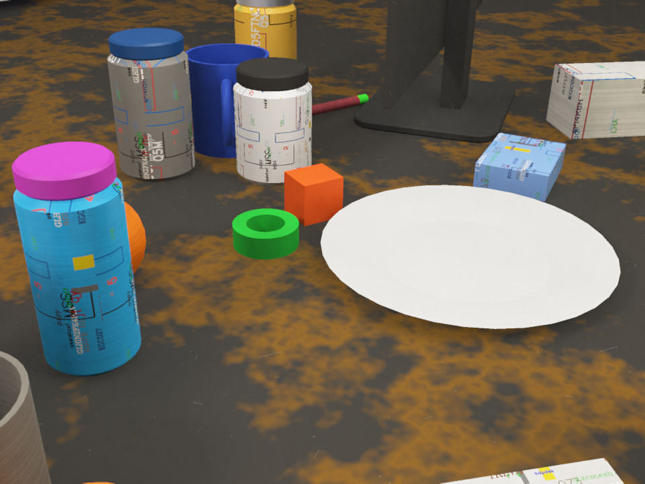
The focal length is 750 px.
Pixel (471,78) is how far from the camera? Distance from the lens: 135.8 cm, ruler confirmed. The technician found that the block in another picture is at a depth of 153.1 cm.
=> 135.8 cm.
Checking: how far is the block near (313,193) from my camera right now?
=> 82 cm.
